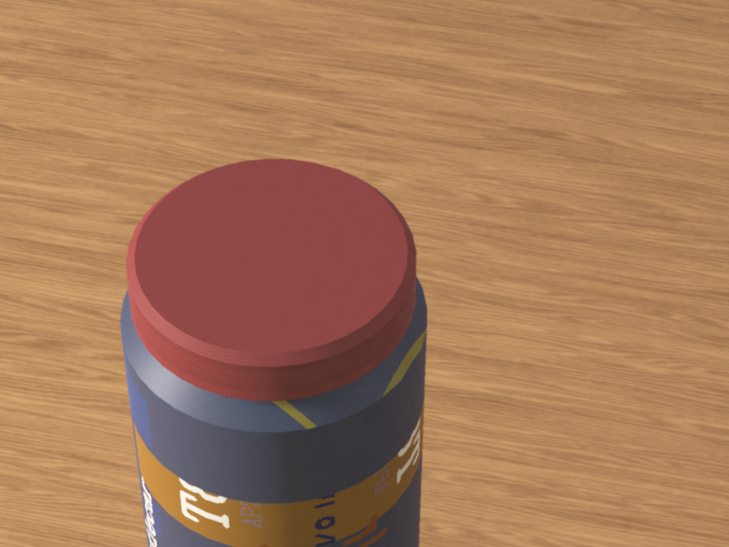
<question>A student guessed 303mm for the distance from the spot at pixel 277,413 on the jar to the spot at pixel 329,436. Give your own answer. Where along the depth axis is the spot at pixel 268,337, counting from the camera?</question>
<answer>About 421mm from the camera.</answer>
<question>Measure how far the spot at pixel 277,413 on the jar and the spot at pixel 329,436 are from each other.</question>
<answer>roughly 13mm</answer>
